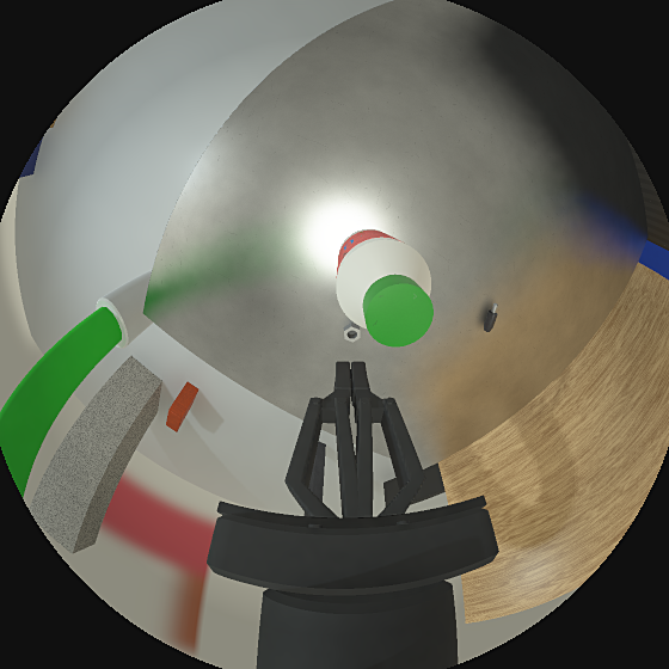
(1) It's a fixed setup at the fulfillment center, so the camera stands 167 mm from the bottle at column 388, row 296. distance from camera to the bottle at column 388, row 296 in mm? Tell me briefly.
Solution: You said it's 167 mm.
